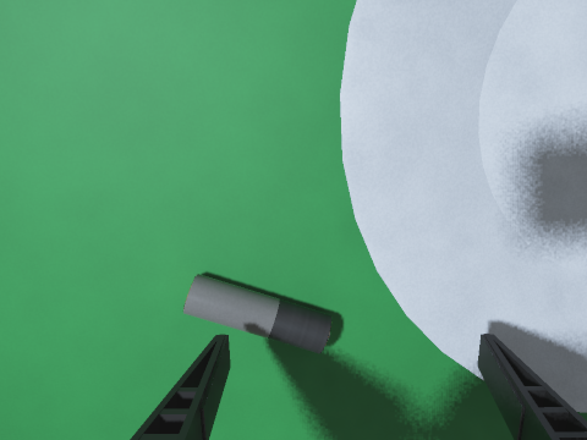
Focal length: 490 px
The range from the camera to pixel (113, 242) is 17.7 centimeters.
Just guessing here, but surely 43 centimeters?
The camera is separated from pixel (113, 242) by 17.7 centimeters.
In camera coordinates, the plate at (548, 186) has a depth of 16.4 centimeters.
